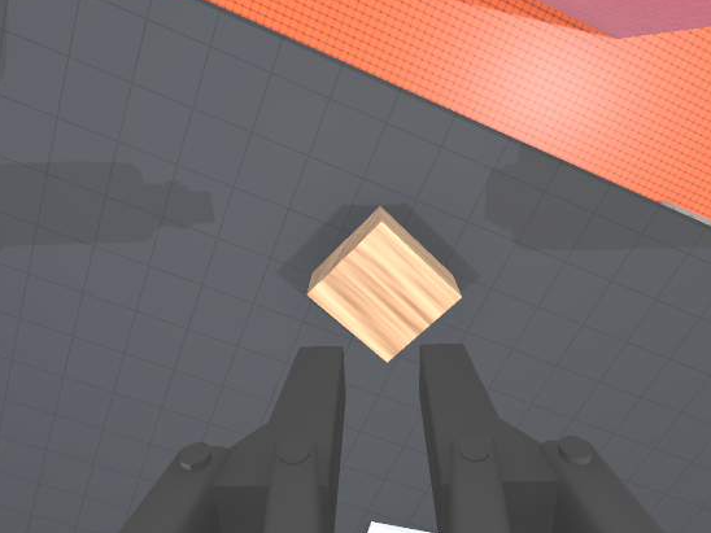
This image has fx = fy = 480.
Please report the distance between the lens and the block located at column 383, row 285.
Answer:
Roughly 21.4 centimetres
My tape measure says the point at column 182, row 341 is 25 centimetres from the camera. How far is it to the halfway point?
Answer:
12.5 centimetres
